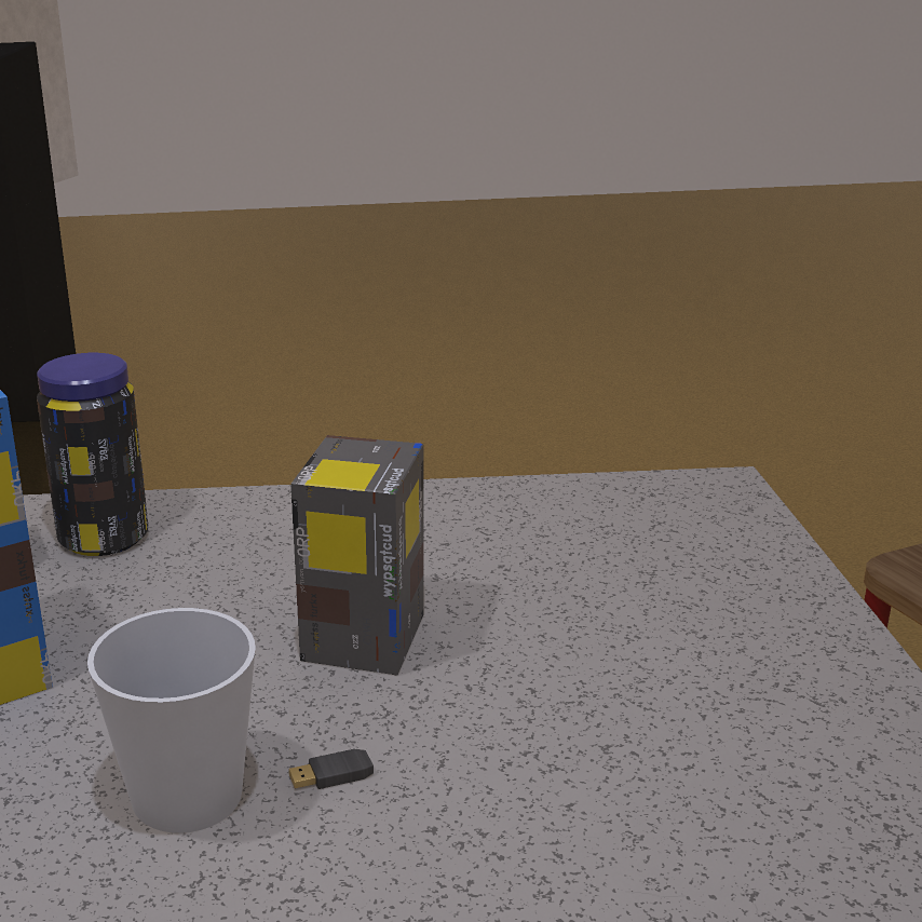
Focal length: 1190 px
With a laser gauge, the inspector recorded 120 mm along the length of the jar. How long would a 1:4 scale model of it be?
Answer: 30 mm
